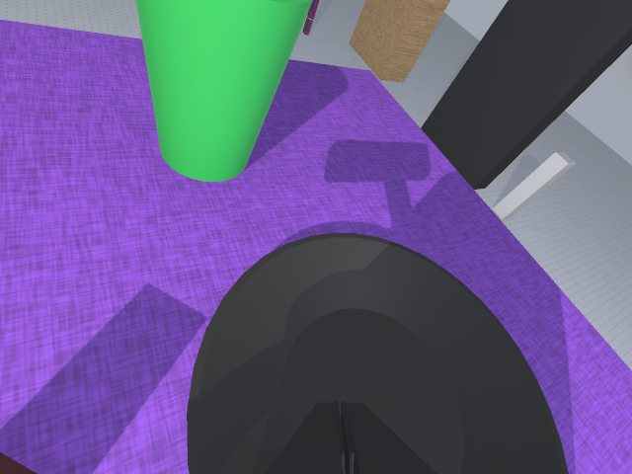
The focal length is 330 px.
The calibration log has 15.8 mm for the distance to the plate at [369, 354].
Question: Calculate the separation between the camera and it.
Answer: I think there's been a mix-up: it looks like 15.8 centimetres, not 15.8 mm.

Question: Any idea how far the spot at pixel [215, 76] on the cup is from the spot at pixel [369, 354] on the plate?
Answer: 14.2 centimetres

